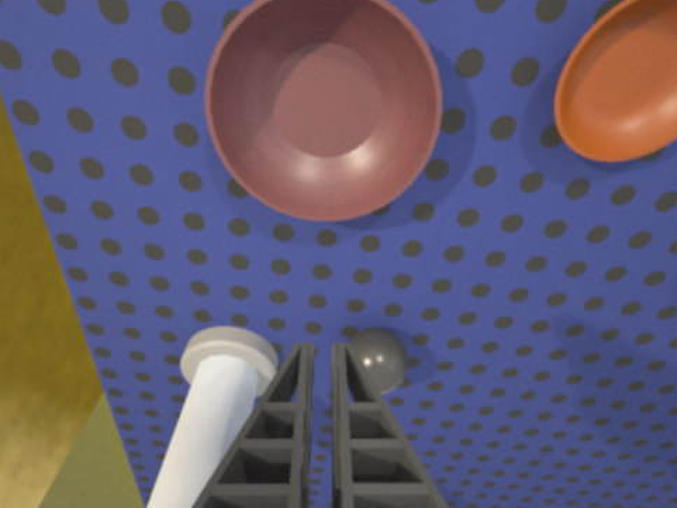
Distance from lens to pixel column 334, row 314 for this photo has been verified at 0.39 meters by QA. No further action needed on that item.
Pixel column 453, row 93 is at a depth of 0.264 meters.
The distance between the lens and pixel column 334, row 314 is 0.39 meters.
